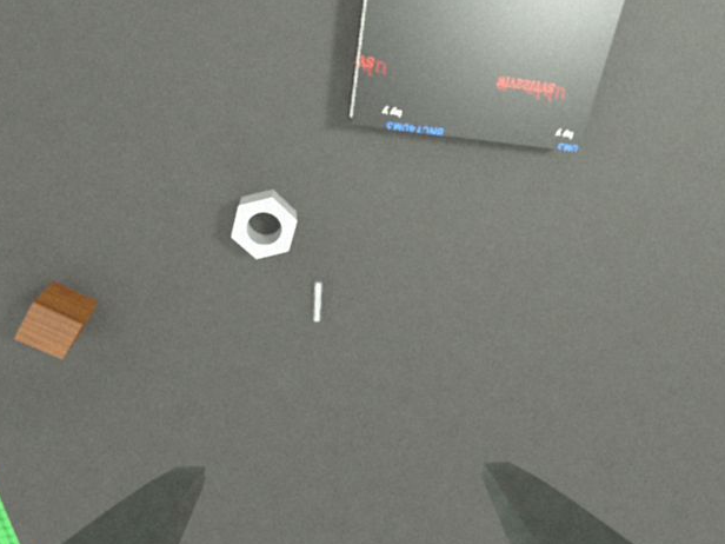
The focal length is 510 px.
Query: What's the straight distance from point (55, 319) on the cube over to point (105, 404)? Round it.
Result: Approximately 4 inches
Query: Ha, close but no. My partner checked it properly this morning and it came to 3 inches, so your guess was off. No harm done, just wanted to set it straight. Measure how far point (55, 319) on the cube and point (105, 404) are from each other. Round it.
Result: 3 inches
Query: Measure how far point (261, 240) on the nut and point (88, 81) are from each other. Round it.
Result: Approximately 4 inches
